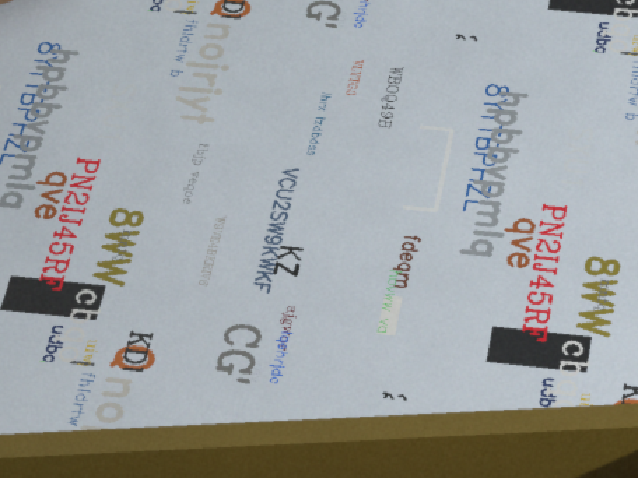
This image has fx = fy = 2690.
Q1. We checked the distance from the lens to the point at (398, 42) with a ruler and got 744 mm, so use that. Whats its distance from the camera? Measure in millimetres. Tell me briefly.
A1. It's 744 mm, as stated.

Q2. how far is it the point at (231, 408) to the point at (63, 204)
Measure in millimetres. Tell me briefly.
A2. It comes to 83 mm.

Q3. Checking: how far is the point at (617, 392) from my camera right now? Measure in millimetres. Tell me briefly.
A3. That's 662 mm.

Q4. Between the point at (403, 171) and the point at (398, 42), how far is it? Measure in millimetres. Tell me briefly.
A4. 48 mm

